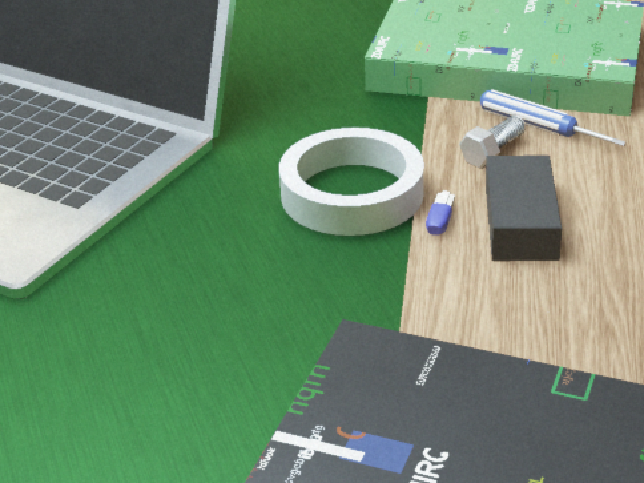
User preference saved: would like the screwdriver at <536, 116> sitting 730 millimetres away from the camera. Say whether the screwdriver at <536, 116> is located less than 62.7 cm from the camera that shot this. no
